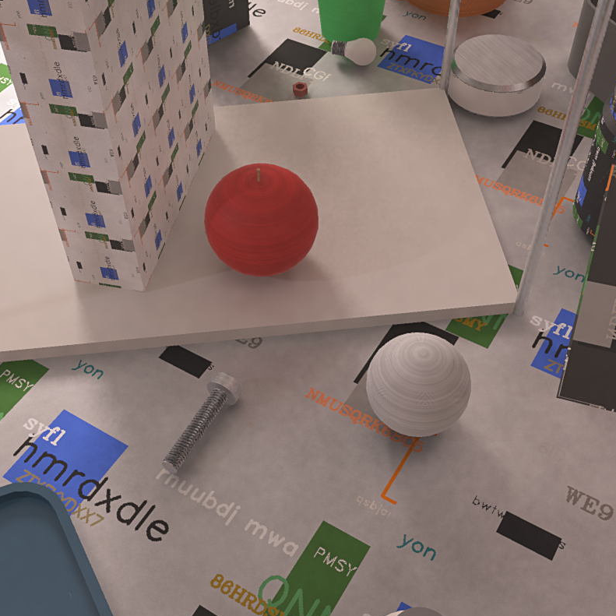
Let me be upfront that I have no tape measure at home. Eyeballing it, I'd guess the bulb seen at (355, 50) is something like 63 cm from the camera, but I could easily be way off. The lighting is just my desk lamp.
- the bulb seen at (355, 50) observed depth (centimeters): 83.2
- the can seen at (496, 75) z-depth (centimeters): 77.8
